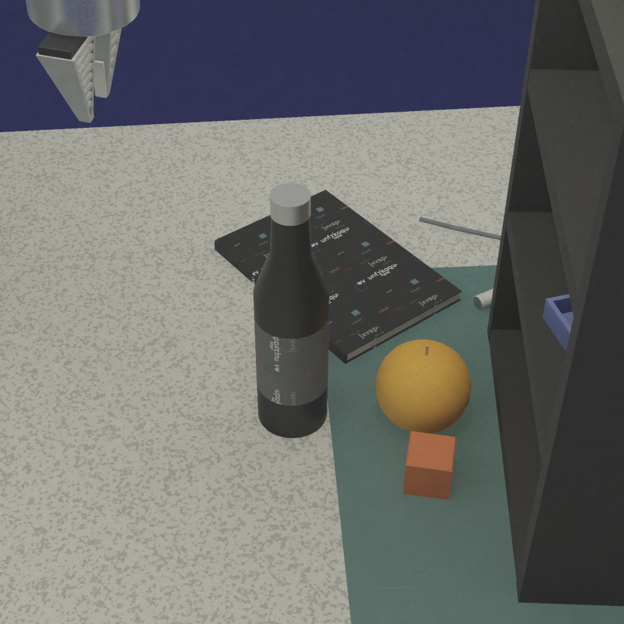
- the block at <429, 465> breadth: 3.6 cm
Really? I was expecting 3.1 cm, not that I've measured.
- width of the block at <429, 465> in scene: 3.6 cm
